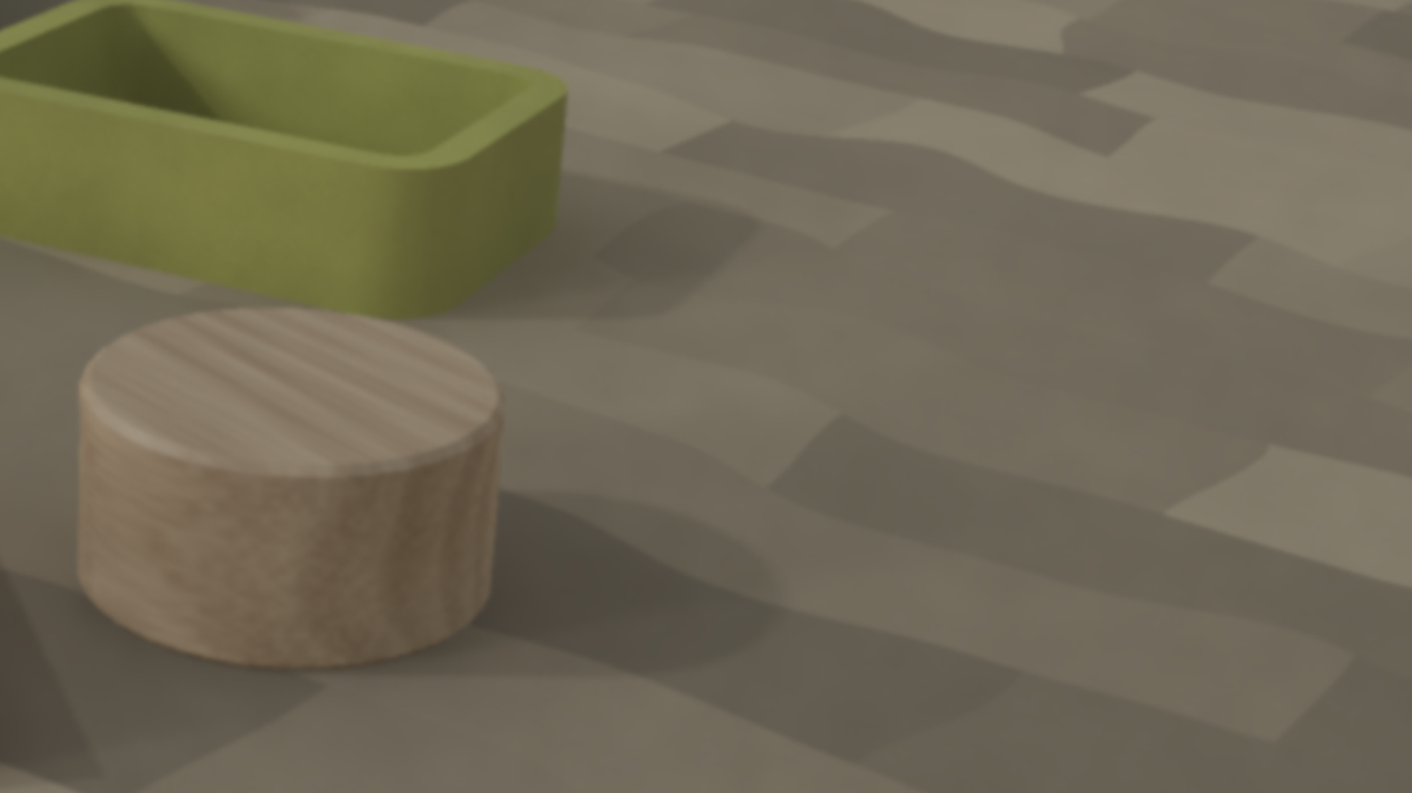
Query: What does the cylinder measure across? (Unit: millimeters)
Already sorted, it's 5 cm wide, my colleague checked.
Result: 50 mm
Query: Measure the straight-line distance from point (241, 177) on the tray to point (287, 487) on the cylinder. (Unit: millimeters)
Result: ~129 mm
